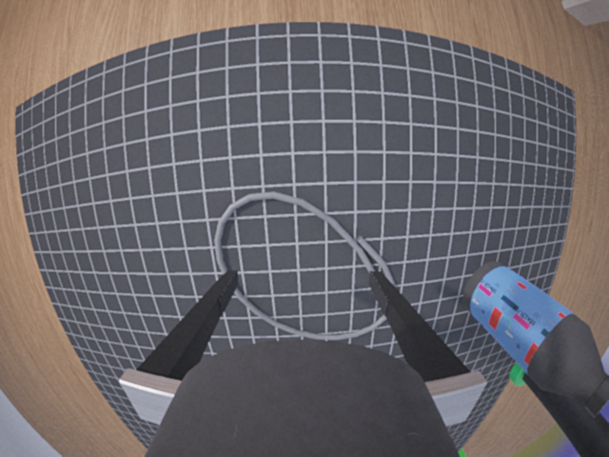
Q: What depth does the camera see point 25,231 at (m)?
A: 0.799 m
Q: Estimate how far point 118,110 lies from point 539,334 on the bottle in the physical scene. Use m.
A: 0.378 m
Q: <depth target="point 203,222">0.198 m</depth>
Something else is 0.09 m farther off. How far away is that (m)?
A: 0.288 m
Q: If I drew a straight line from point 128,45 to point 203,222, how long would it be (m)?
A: 0.969 m
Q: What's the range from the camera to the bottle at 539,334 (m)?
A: 0.129 m
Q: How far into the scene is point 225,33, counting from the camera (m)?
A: 0.156 m
